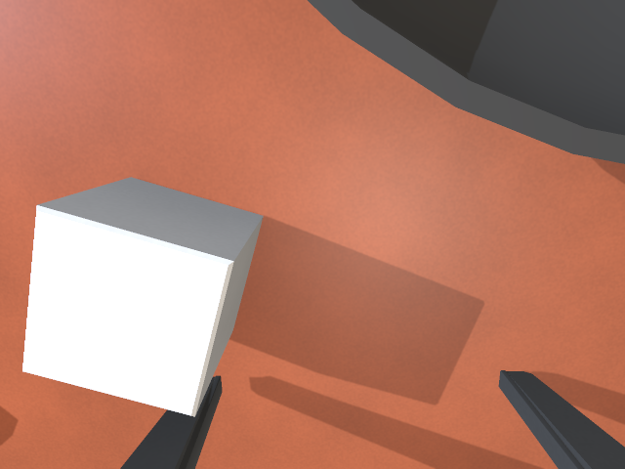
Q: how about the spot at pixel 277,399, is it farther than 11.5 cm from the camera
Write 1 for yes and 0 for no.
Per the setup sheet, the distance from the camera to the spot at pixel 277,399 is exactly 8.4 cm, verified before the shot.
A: 0
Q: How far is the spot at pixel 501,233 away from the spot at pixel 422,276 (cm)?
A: 1.6 cm
